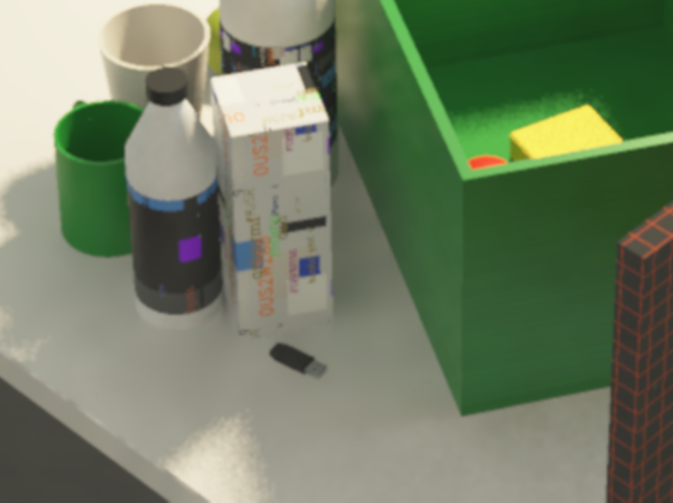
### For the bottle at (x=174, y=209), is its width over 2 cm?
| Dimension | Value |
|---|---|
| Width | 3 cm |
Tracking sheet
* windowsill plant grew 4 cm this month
yes

